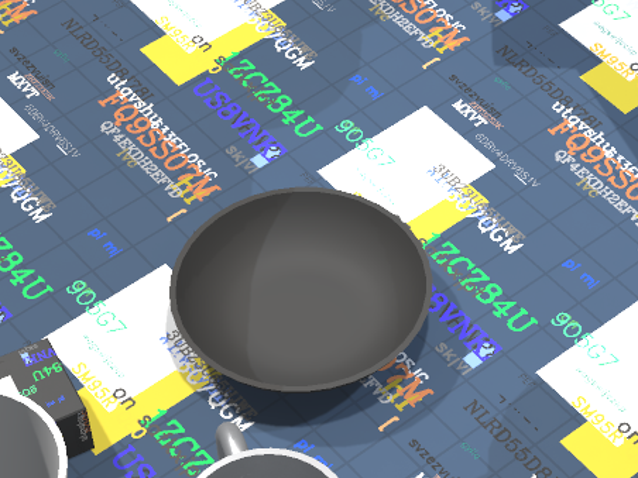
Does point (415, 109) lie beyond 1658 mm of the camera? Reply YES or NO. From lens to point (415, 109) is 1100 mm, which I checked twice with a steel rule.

NO.

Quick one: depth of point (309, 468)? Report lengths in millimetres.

858 mm.

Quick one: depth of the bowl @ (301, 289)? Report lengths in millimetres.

1020 mm.

